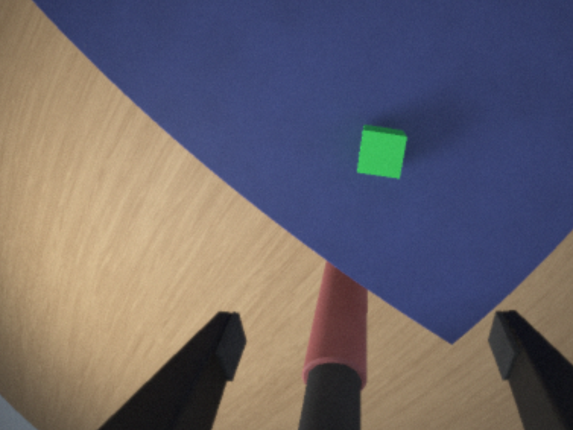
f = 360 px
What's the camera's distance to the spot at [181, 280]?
1382 mm

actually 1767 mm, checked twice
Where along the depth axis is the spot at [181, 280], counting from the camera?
1767 mm

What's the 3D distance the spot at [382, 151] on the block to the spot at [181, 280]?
1572 mm

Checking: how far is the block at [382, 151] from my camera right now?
396 mm

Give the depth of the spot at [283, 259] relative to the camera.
1585 mm

